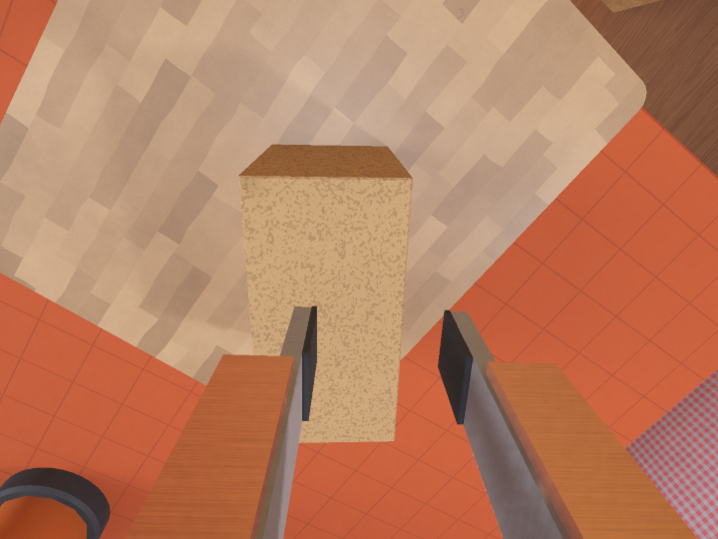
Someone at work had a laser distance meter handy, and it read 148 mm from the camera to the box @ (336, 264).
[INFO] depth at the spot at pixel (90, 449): 273 mm.
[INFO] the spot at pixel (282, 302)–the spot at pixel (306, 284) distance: 11 mm.
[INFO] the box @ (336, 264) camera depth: 148 mm.
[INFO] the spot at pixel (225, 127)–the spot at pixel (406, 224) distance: 109 mm.
